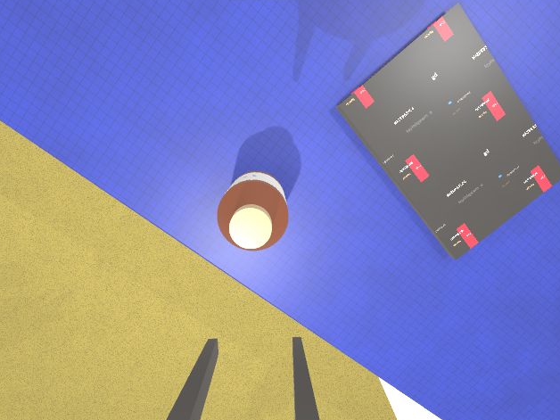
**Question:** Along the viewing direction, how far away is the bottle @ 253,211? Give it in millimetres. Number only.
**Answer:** 251

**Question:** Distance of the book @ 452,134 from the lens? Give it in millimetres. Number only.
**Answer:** 348

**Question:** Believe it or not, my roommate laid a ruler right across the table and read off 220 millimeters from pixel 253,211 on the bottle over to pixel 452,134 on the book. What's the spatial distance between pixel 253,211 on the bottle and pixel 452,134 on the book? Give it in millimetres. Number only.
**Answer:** 220

